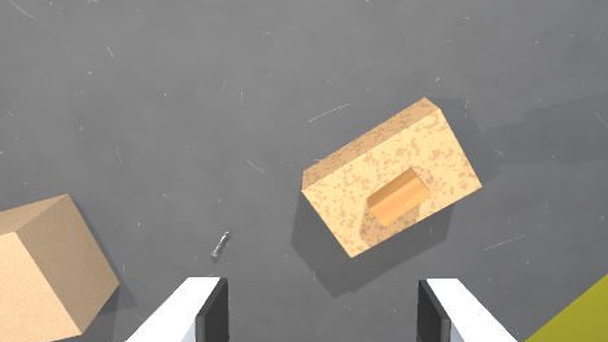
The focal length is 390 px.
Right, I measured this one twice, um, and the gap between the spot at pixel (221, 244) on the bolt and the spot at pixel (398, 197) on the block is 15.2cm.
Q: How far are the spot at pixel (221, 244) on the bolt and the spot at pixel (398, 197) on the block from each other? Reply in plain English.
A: 15.2cm
